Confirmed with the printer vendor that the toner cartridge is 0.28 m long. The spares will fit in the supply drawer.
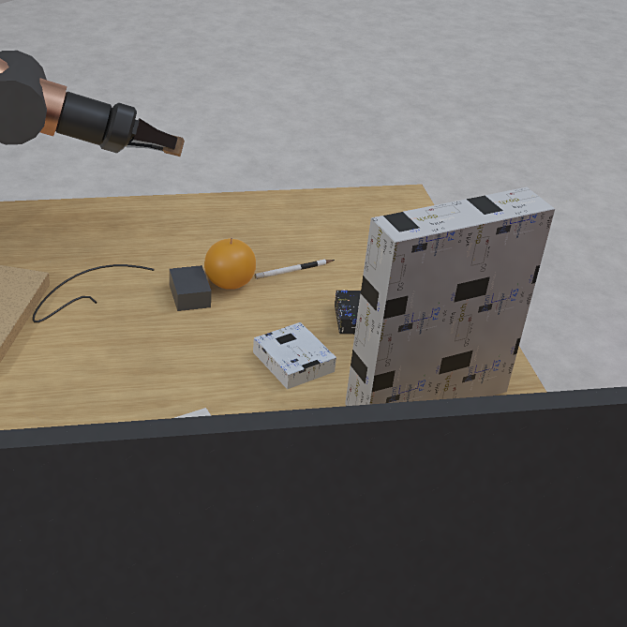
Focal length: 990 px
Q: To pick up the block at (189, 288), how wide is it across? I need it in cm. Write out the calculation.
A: Depth ≈ 139.6 cm
Opposite edges: (171, 290), (209, 285)
Size in the image = √((209 - 171)² + (290 - 285)²) = 38 px
Actual size = depth × size in the image / focal length = 139.6 × 38 / 990 = 5.4 cm
